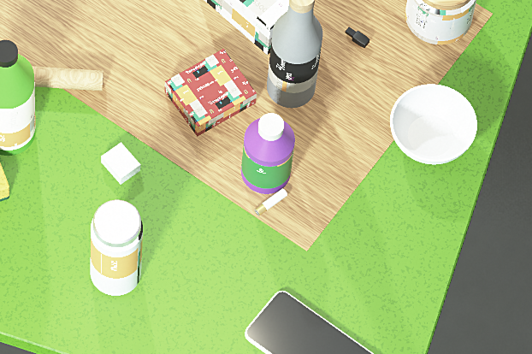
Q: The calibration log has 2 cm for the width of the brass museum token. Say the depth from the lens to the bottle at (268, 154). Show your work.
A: Real span ≈ 5.9 cm
Edges: (243, 150), (292, 156)
Span in the image = sqrt((292 - 243)^2 + (156 - 150)^2) = 49 px
Focal length ≈ 3240 px
Distance from the camera = focal length * real span / span in the image = 3240 * 5.9 / 49 = 390.1 cm
